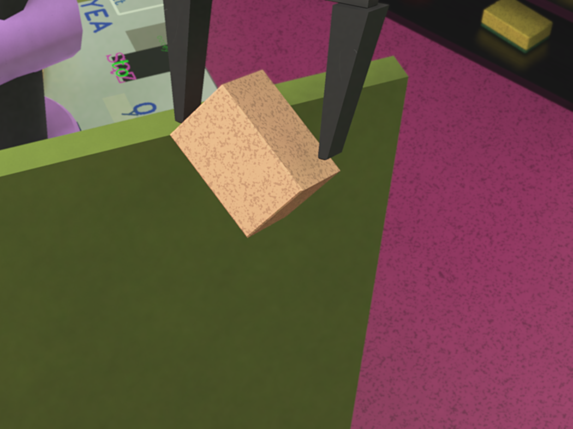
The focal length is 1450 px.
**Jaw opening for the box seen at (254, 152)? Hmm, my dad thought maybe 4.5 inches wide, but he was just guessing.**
Approx. 2.3 inches

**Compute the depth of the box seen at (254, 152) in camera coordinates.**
Approx. 28.2 inches

